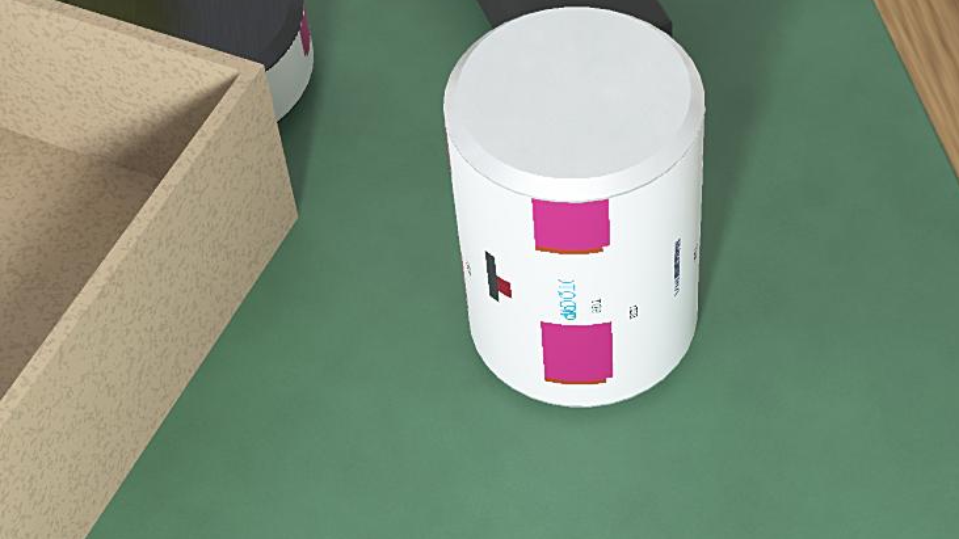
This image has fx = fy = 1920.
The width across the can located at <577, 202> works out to 2.8 in.
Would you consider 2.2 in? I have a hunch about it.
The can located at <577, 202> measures 2.8 in across.
